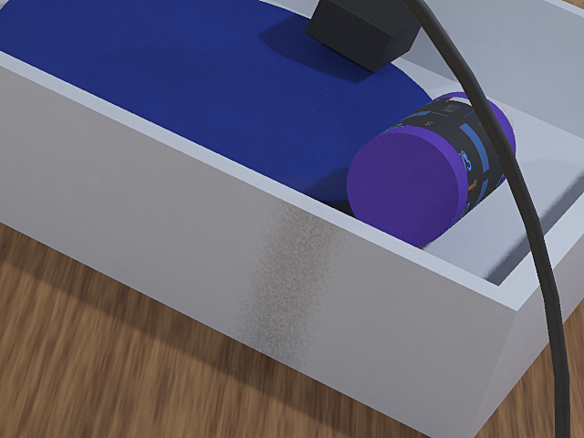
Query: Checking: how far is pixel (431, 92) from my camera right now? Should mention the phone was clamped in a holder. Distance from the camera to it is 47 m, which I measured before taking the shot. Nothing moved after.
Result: That 47 m doesn't fit this picture. I'd estimate 47 inches.
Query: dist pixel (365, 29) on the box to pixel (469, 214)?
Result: ~5.4 inches.
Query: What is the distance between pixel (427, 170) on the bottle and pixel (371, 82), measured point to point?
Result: ~8.9 inches.
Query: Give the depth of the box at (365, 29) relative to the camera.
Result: ~44.4 inches.
